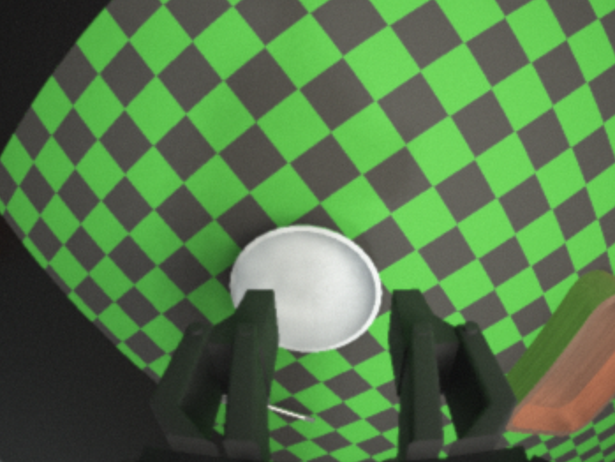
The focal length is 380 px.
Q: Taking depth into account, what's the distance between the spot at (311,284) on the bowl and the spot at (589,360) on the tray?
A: 276 millimeters.
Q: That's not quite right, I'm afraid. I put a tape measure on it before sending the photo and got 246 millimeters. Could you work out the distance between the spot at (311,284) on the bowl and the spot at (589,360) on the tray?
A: 246 millimeters.
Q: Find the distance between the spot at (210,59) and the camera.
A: 185 millimeters.
